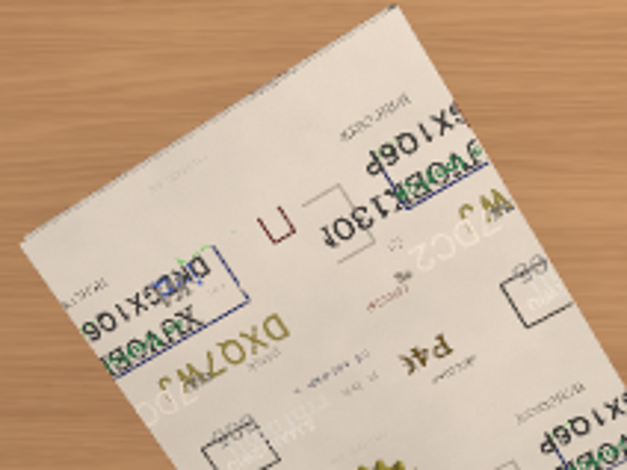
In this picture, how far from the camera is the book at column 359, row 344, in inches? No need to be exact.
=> The depth is 15 inches.
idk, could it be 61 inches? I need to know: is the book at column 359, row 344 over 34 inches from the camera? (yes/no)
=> No
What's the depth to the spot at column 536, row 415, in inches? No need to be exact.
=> Depth: 16 inches.
